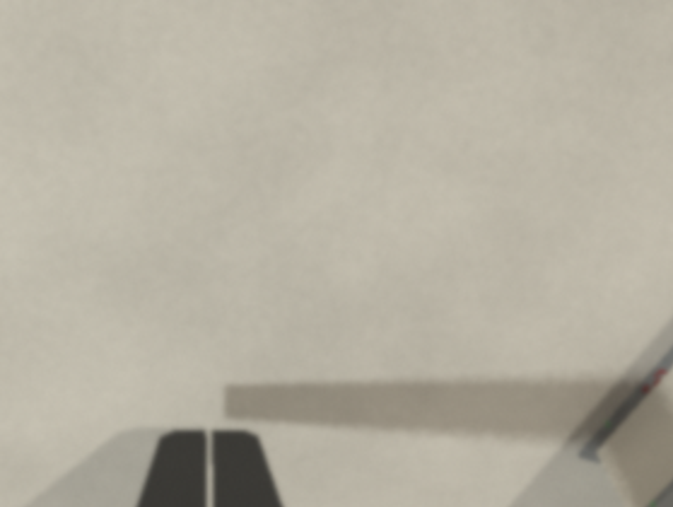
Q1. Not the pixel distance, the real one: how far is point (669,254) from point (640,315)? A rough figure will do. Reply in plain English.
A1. Looks like 1 cm.

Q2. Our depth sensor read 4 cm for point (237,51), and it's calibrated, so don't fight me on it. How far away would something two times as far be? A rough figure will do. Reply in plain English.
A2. That would be 8 cm.

